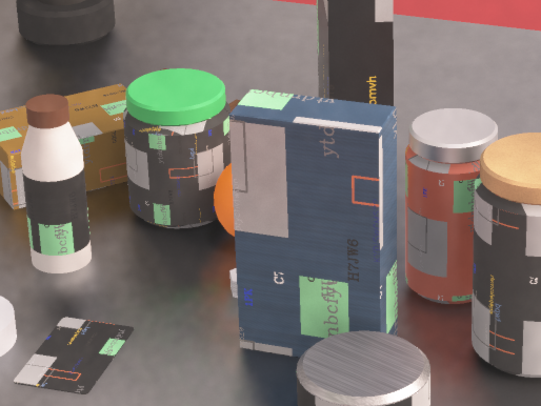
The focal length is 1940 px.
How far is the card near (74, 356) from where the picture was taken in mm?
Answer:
It's about 1315 mm away.
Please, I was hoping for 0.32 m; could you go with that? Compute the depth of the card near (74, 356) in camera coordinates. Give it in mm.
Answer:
Estimated at 1315 mm.
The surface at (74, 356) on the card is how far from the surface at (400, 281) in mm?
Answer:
~243 mm
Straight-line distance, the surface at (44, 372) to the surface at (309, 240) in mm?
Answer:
roughly 201 mm
